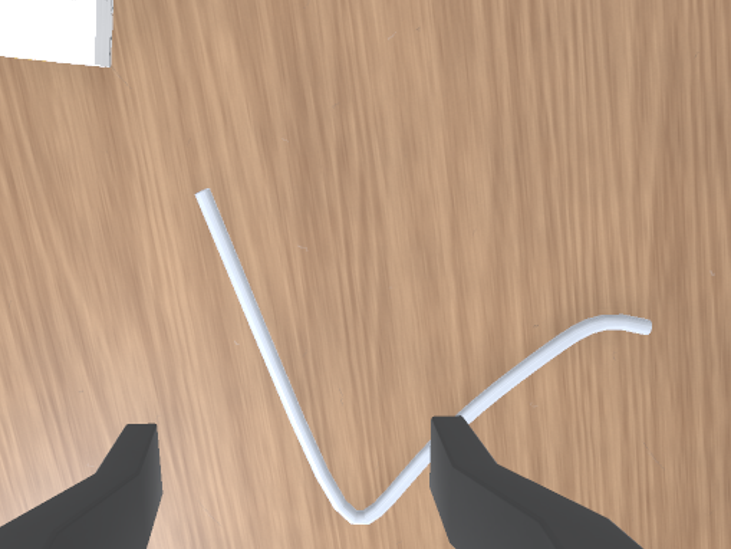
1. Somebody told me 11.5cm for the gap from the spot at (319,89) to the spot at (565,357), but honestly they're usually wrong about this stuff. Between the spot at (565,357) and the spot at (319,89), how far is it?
about 14.7cm
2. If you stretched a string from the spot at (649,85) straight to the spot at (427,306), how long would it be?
about 11.7cm
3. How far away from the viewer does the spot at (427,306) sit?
about 27.9cm
